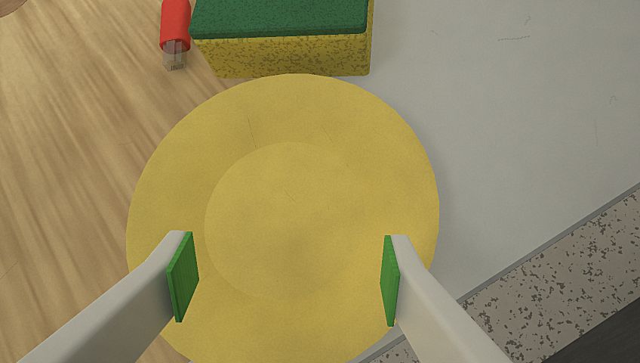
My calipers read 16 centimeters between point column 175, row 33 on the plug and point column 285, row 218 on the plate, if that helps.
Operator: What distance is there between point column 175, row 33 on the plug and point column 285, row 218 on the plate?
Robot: 16 centimeters
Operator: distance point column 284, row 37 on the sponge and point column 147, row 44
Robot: 13.1 centimeters
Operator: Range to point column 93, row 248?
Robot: 24.7 centimeters
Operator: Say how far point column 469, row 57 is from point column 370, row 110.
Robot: 8.2 centimeters
